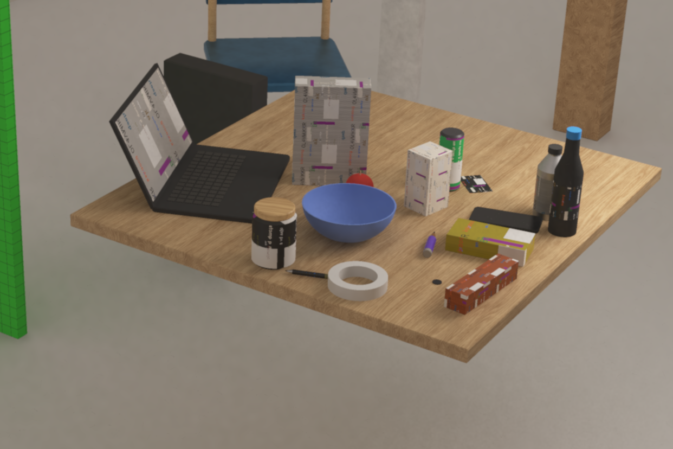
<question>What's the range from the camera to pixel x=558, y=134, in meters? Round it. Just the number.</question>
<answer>5.8</answer>
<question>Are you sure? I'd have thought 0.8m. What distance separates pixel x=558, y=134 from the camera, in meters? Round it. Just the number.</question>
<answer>5.8</answer>
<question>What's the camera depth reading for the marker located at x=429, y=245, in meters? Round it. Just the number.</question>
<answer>3.2</answer>
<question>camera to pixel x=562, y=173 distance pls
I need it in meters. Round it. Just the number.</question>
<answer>3.2</answer>
